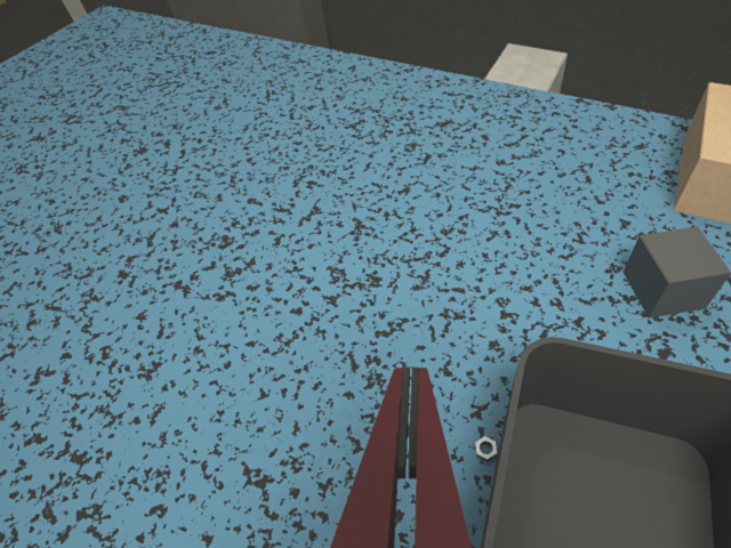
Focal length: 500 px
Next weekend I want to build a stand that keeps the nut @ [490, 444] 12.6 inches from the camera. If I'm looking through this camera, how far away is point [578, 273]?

11.8 inches

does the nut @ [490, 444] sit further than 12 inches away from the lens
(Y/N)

N

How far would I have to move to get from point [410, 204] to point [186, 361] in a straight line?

7 inches

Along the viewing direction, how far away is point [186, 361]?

11.7 inches

